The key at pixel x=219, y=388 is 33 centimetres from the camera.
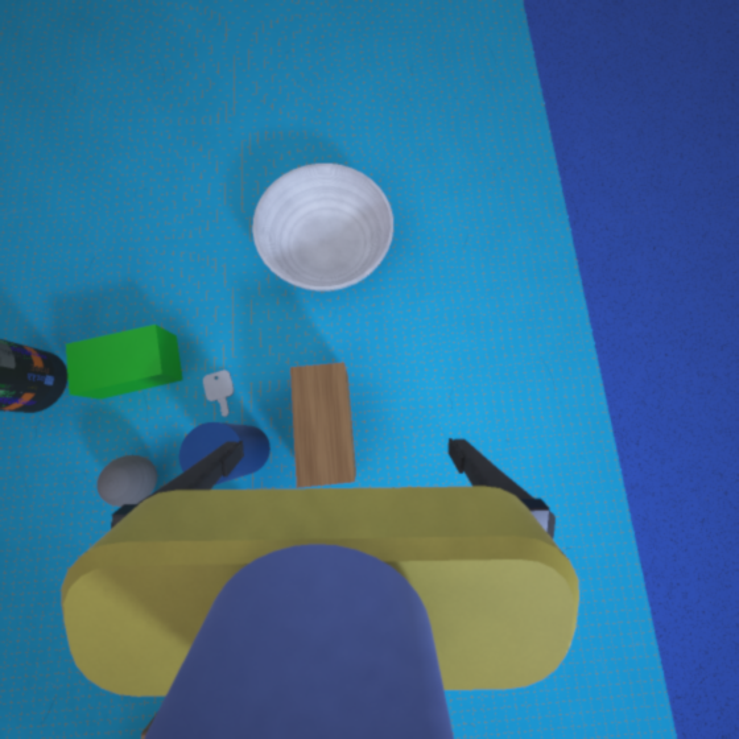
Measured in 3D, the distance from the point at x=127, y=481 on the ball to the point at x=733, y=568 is 132 centimetres.
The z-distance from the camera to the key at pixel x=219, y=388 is 33 centimetres.
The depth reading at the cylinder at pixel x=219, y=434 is 25 centimetres.
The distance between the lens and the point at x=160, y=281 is 35 centimetres.
